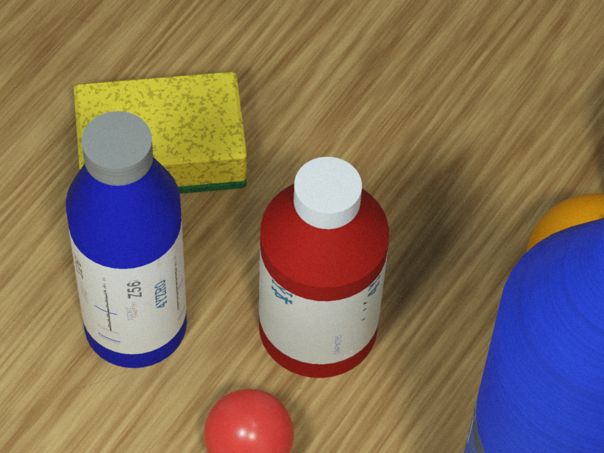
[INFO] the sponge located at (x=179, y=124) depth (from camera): 95.8 cm
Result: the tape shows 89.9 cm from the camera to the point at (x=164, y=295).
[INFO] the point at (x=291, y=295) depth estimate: 88.5 cm
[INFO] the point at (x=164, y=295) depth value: 89.9 cm
